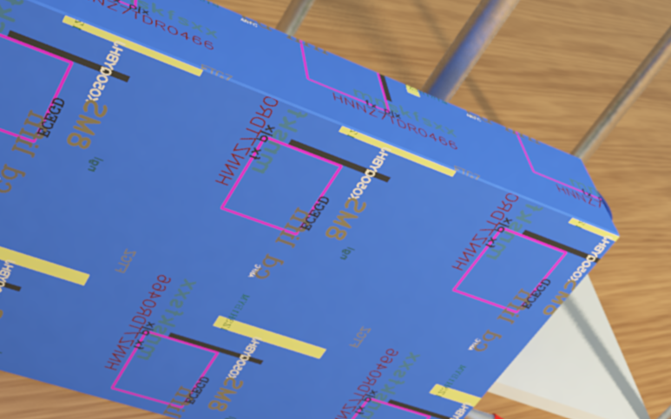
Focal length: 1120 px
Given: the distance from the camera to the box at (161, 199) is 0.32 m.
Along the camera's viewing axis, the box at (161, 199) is 0.32 m out.
